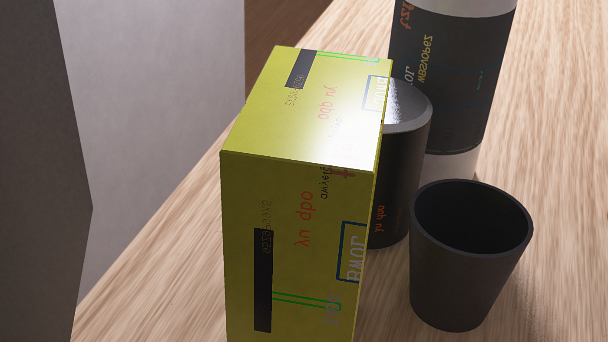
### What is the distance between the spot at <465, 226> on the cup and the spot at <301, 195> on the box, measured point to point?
20.7 cm

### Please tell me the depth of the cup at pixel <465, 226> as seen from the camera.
42.8 cm

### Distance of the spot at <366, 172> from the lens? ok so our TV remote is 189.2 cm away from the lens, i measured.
24.2 cm

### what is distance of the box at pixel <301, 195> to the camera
25.4 cm

